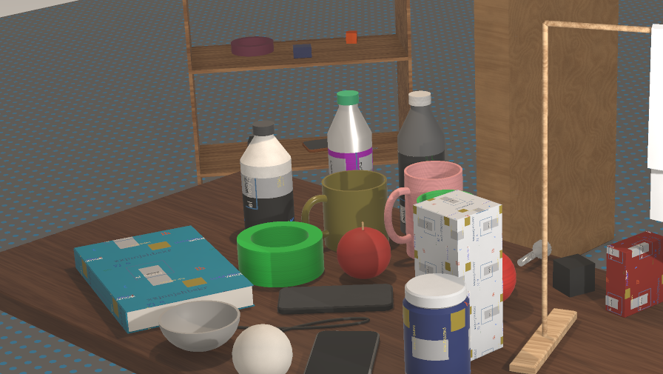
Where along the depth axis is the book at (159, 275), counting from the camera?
Approximately 1.95 meters
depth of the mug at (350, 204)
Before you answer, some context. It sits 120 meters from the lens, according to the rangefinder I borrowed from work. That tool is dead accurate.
About 2.04 meters, going by the photo. Is 120 meters a typo?
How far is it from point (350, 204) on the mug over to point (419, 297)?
Approximately 0.42 meters
